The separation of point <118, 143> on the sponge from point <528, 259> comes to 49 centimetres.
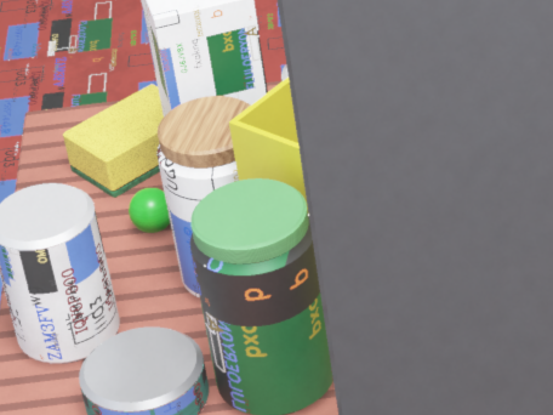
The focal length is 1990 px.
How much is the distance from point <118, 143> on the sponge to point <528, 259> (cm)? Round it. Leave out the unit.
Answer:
49
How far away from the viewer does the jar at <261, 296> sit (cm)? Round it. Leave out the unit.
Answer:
109
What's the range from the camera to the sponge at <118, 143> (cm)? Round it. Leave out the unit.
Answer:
134
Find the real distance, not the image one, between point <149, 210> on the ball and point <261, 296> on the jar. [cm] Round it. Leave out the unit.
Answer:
22
